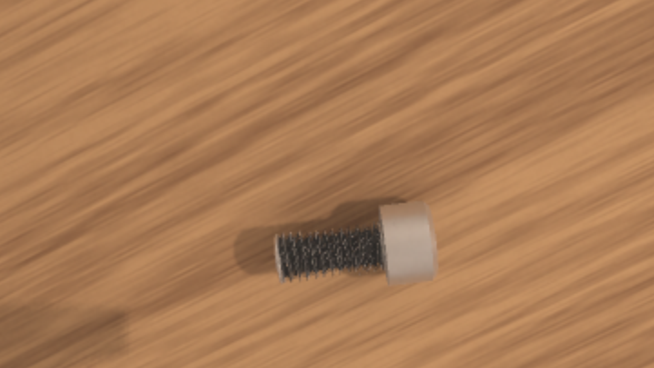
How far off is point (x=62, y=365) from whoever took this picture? around 20.4 cm
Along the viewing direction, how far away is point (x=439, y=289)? around 20.1 cm
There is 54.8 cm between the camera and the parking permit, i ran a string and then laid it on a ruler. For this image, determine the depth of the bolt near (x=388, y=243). around 18.1 cm
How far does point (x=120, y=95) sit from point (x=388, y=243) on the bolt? around 7.1 cm
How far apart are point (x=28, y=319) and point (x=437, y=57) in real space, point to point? around 11.7 cm
